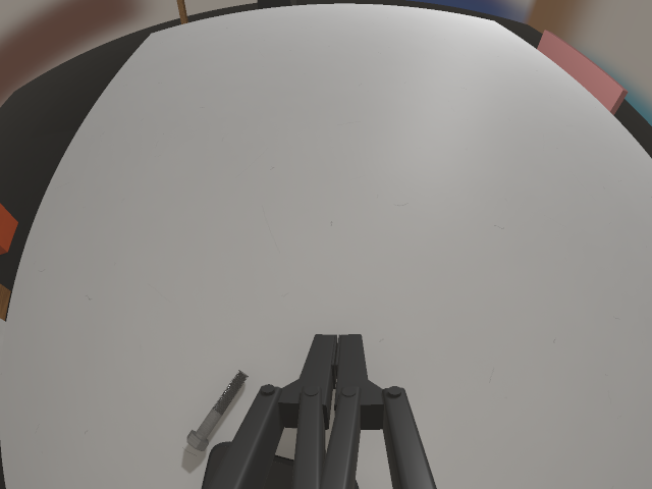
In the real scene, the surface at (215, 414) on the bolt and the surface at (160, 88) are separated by 34.5 centimetres, point to point.
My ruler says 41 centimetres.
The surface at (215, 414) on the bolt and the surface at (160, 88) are 41 centimetres apart.
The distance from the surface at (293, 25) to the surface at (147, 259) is 49.5 centimetres.
